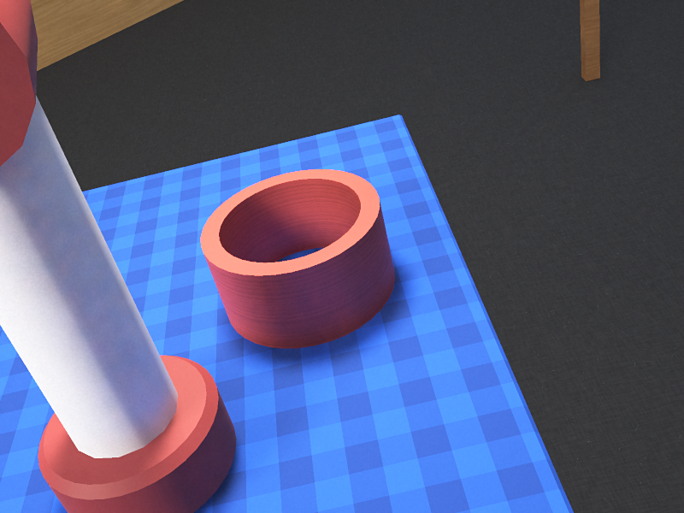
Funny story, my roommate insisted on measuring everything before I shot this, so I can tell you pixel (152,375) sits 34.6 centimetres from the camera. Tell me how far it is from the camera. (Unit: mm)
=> Depth: 346 mm.
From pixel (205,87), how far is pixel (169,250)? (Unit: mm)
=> 2740 mm
